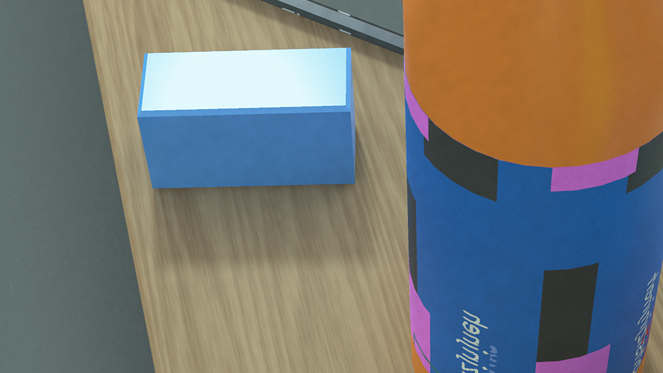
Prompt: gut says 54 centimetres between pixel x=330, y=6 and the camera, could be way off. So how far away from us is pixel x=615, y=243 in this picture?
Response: Estimated at 37.8 centimetres.

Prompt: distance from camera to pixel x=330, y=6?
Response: I'd estimate 54.3 centimetres.

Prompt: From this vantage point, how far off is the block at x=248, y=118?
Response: About 48.3 centimetres.

